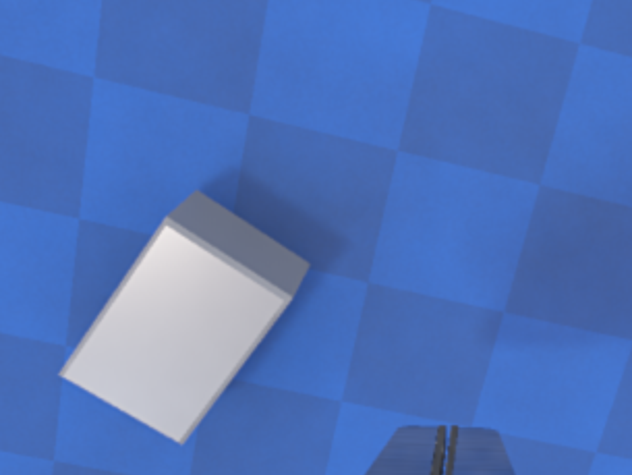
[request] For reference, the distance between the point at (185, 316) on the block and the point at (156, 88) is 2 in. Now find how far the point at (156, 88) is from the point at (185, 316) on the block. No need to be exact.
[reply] 2 in
